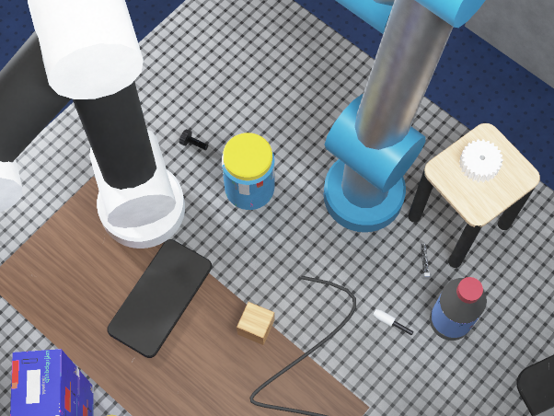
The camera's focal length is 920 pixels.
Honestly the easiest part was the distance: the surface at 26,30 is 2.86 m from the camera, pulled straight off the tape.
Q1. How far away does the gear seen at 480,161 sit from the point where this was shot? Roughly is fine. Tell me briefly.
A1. The camera is 1.3 m from the gear seen at 480,161.

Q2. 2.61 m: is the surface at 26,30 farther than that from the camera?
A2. yes

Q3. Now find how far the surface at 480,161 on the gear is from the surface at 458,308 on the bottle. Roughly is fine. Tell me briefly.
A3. 0.21 m

